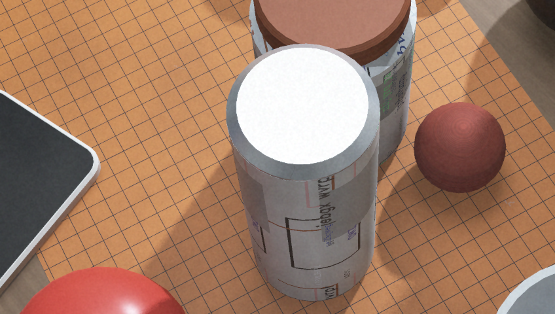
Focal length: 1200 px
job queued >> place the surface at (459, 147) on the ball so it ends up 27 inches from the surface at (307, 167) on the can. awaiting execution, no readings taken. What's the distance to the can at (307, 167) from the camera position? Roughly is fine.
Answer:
16 inches
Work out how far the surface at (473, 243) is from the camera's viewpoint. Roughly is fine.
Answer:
21 inches
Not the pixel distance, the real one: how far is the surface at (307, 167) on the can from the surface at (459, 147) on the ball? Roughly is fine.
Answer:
5 inches
